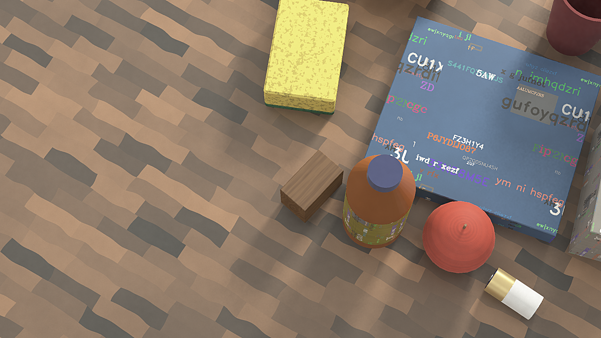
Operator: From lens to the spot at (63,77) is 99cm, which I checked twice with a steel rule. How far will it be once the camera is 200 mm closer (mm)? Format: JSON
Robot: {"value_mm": 790}
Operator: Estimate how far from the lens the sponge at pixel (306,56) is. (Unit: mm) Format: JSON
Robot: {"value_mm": 956}
